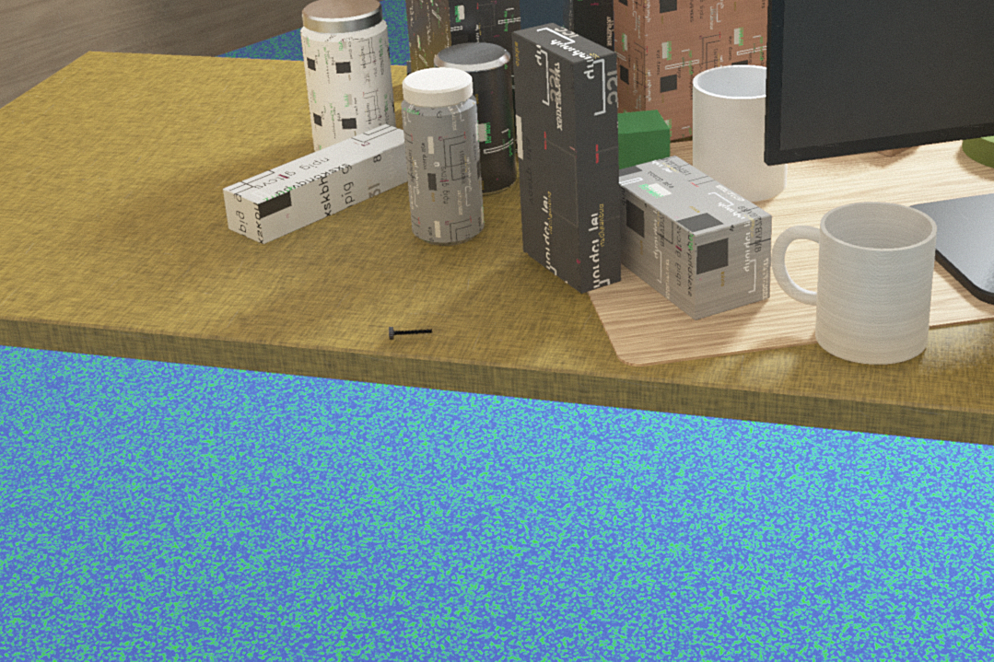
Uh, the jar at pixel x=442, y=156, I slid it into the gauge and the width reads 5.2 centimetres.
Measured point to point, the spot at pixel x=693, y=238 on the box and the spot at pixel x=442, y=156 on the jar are 20.7 centimetres apart.
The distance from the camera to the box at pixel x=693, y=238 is 96.6 centimetres.
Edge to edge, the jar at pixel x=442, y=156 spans 5.2 centimetres.
